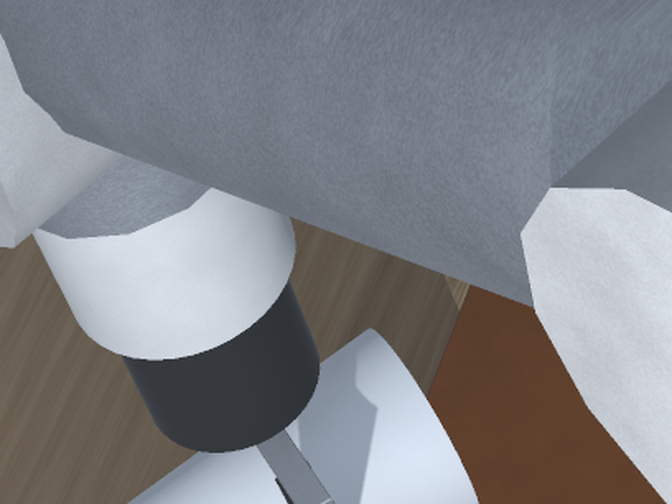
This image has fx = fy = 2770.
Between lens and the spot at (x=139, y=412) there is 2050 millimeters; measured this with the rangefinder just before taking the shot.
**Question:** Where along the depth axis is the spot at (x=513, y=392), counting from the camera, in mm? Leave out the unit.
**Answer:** 1673

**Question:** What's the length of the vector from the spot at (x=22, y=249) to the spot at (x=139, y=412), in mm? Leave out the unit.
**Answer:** 199

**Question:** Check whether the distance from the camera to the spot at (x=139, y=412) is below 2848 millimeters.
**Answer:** yep

